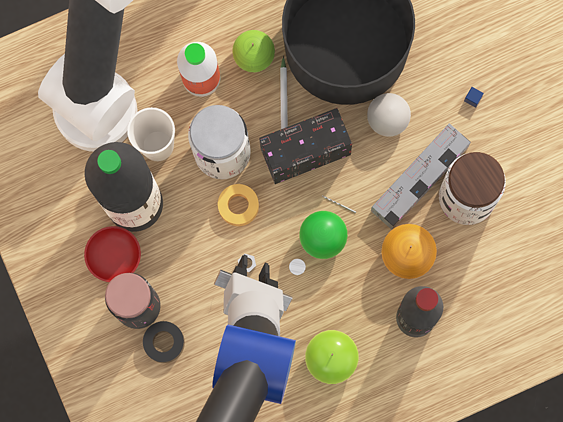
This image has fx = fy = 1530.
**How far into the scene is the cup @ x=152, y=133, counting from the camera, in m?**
2.4

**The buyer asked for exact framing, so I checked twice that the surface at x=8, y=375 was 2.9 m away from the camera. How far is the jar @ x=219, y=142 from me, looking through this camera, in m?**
2

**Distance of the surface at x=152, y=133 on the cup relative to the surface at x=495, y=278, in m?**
0.5

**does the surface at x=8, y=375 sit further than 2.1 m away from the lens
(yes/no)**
Yes

